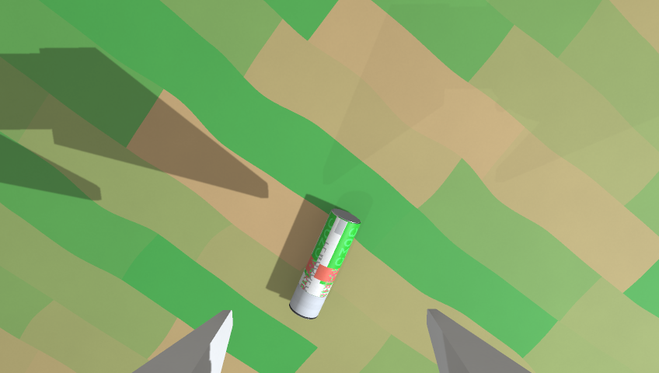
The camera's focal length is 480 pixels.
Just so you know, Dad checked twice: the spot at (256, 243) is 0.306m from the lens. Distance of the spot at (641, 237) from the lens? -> 0.308m
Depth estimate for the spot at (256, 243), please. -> 0.306m
